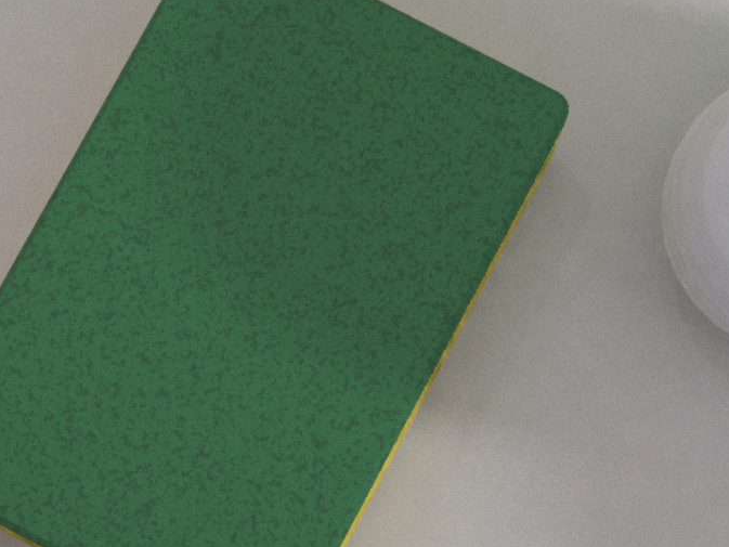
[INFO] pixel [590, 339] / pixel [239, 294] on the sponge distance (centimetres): 6
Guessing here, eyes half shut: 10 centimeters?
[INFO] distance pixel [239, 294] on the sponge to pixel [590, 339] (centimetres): 6
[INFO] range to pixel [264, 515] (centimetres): 37
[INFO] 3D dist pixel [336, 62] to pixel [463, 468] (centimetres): 7
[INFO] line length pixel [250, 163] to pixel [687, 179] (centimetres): 6
